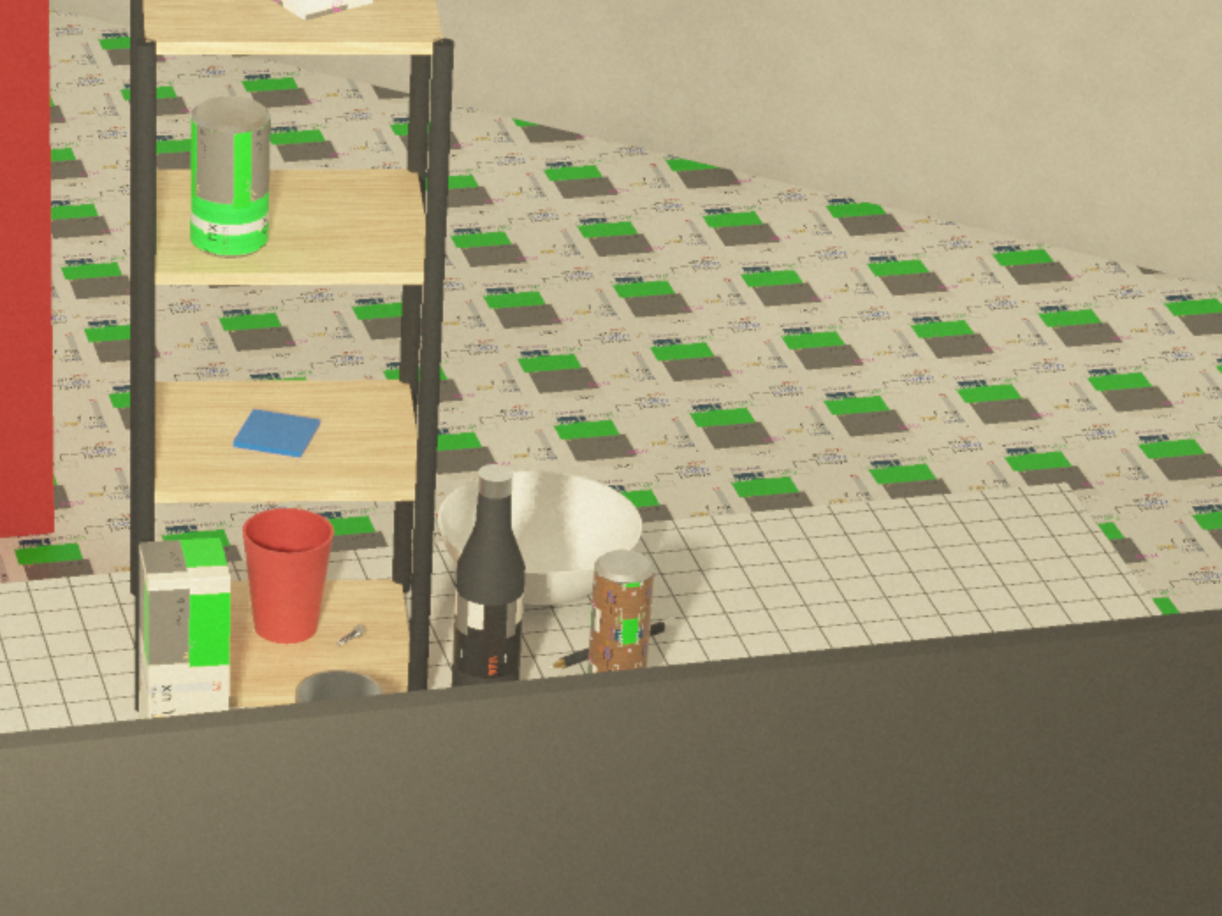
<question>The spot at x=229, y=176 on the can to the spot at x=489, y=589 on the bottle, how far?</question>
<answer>1.5 feet.</answer>
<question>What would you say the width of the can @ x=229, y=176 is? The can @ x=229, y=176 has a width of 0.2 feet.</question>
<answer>0.2 feet.</answer>
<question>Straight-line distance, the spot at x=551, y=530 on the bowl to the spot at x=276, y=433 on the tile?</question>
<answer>1.2 feet.</answer>
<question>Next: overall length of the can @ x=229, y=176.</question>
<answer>0.4 feet.</answer>
